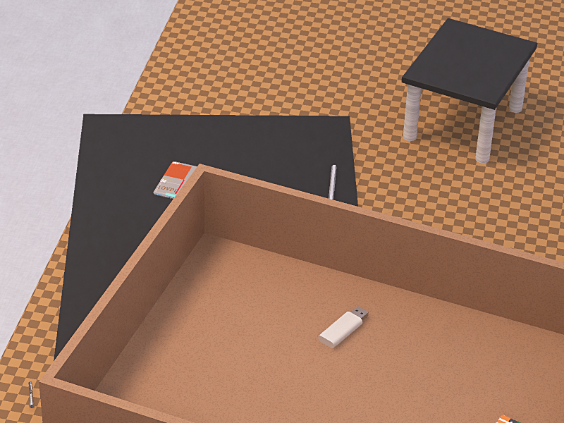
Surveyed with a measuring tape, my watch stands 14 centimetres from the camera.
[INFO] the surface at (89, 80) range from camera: 276 centimetres
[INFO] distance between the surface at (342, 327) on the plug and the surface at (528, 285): 16 centimetres
